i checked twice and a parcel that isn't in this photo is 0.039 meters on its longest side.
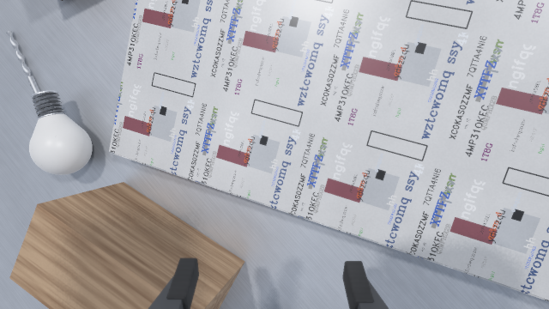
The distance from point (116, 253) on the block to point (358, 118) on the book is 0.119 meters.
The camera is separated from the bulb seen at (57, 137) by 0.185 meters.
